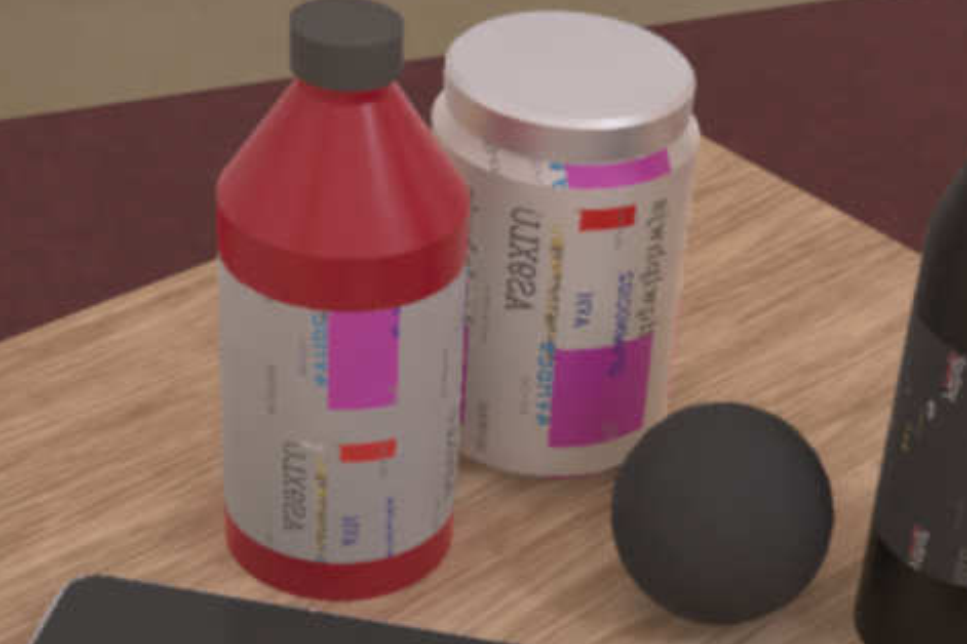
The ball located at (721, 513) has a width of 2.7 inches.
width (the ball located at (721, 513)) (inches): 2.7
